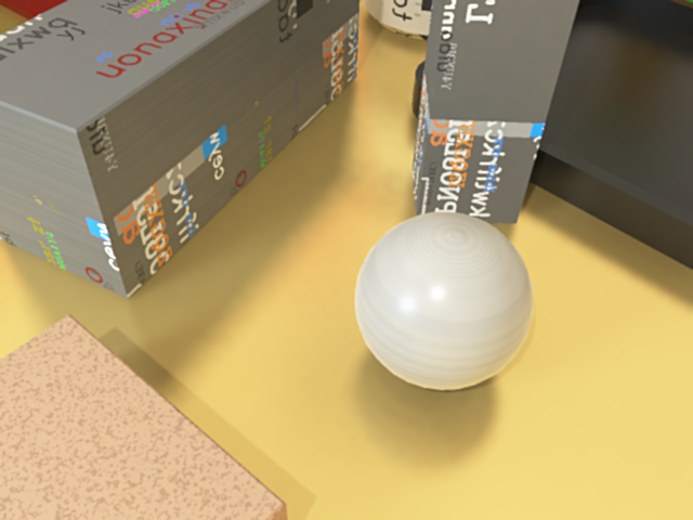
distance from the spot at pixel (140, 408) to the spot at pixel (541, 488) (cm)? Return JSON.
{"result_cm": 12}

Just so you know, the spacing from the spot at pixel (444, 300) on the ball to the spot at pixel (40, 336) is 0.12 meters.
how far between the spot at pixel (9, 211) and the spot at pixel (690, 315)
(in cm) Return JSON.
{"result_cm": 25.9}

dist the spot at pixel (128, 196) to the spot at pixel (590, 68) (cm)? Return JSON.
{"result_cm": 27.3}

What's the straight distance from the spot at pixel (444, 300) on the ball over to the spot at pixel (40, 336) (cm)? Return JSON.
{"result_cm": 12}

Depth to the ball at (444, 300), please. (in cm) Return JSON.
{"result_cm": 18.6}

